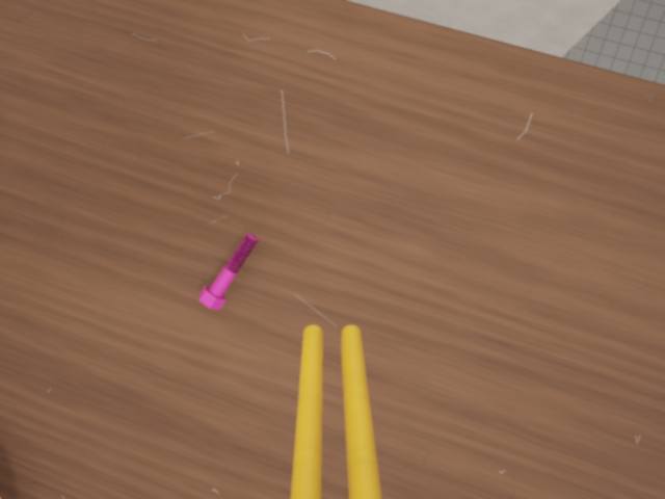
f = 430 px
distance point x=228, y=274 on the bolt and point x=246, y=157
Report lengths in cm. 6.6
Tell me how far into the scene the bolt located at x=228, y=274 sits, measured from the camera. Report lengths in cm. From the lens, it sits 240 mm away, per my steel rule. 24
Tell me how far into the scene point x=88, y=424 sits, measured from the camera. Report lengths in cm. 26.7
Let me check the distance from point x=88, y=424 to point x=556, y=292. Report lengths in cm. 28.8
